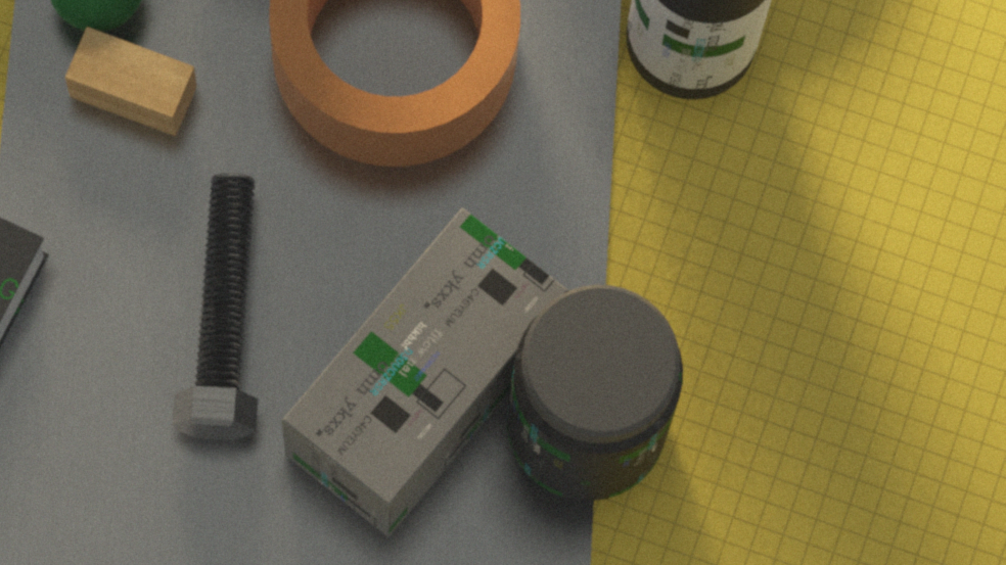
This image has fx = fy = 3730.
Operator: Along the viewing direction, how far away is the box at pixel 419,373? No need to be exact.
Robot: Its depth is about 1.5 m.
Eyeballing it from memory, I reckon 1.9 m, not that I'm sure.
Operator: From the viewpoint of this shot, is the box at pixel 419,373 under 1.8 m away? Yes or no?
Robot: Yes
